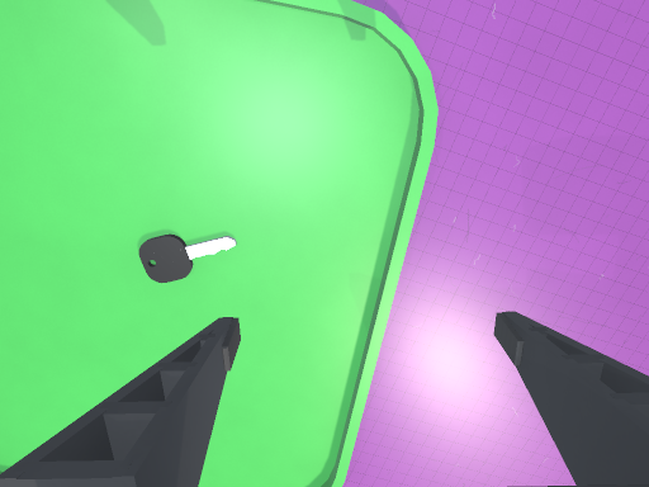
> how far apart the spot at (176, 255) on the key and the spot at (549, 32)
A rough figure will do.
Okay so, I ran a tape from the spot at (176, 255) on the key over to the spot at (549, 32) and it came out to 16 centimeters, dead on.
16 centimeters
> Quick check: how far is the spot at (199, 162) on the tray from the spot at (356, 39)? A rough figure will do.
7 centimeters
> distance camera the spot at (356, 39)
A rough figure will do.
15 centimeters
